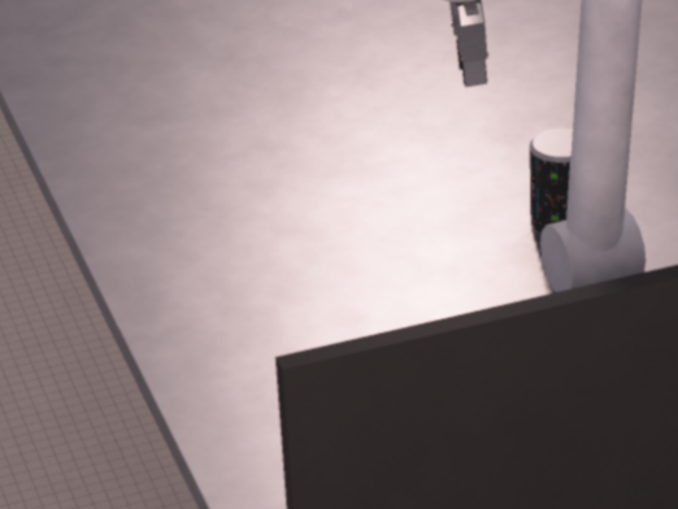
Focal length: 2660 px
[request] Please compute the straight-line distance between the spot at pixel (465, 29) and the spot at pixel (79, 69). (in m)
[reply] 0.78
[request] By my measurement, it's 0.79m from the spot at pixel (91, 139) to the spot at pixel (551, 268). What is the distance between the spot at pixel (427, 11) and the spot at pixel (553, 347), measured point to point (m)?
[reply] 1.39
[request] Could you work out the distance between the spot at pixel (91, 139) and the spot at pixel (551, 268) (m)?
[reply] 0.79
